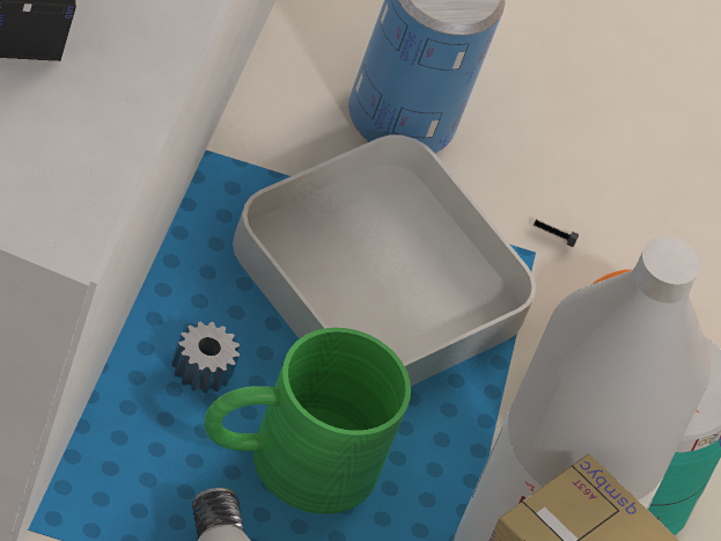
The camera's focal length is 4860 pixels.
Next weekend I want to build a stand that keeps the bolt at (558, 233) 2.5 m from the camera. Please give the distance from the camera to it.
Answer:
approx. 2.84 m
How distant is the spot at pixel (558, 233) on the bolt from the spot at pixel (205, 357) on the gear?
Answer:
approx. 0.25 m
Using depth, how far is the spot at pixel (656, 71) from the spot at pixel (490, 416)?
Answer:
approx. 0.3 m
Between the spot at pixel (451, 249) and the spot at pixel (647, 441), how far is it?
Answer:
approx. 0.35 m
